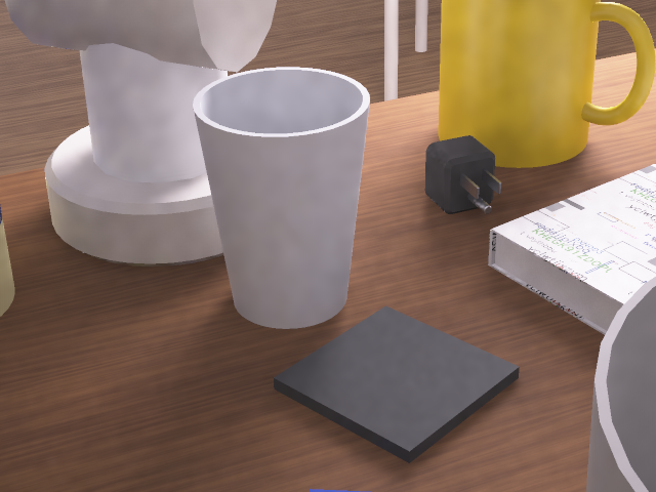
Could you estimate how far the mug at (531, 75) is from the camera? The camera is 65.4cm from the mug at (531, 75).
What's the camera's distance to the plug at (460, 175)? I'd say 62.2cm.
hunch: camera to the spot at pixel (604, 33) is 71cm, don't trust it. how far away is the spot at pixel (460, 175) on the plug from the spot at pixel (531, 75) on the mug I'd say 7.6cm.
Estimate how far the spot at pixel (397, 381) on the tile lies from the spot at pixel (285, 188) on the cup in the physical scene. Close to 9.2cm.
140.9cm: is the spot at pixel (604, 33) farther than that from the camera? yes
